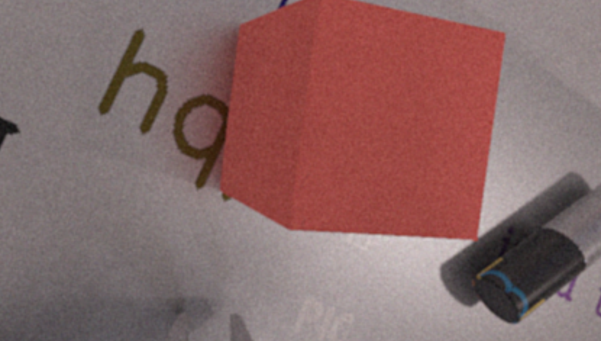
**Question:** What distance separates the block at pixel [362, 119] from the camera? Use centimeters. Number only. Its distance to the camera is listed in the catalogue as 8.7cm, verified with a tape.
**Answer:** 8.7

